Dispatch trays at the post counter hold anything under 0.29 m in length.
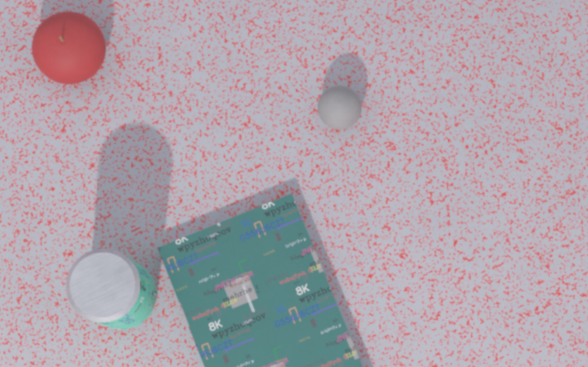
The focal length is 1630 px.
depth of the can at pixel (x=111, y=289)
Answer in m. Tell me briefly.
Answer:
Maybe 1.46 m.
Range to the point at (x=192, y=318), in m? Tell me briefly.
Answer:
1.56 m or so.
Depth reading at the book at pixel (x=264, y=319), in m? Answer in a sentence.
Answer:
I'd estimate 1.56 m.
